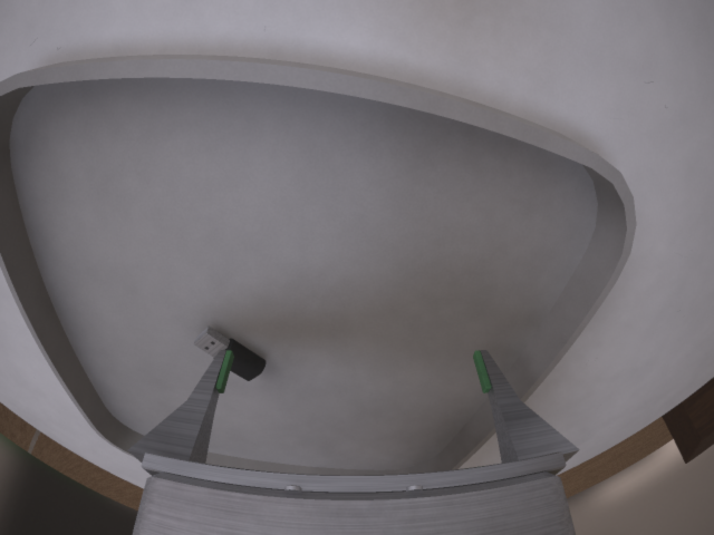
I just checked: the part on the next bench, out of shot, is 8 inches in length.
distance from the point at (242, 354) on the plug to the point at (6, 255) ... 5 inches
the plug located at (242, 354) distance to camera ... 6 inches
